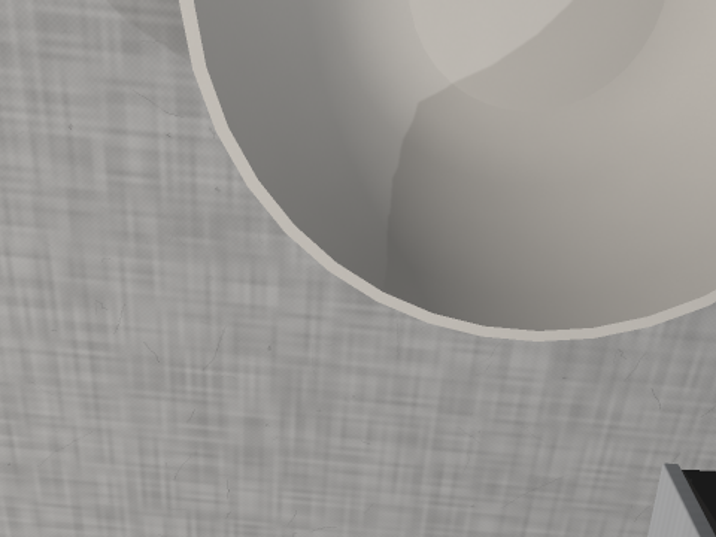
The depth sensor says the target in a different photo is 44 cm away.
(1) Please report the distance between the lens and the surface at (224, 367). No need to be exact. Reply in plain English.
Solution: It's 25 cm away.
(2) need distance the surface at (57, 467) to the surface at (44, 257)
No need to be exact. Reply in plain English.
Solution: That's roughly 9 cm.
